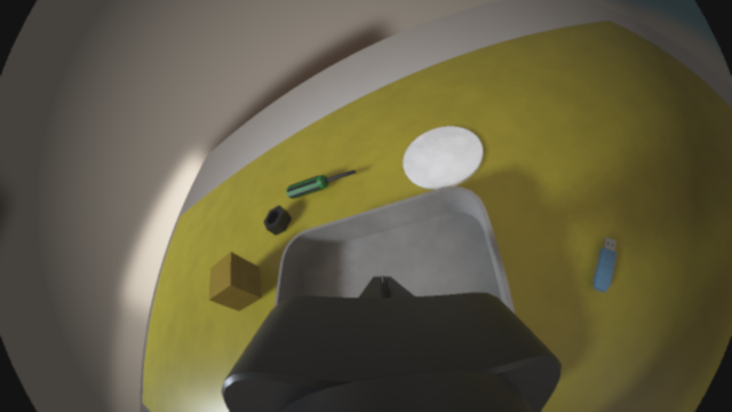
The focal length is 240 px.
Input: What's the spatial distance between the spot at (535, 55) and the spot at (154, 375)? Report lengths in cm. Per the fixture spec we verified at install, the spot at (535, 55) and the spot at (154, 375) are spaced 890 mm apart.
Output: 89 cm
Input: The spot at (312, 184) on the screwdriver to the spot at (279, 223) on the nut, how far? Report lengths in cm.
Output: 6.2 cm
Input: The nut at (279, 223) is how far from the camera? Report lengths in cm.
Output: 27.7 cm
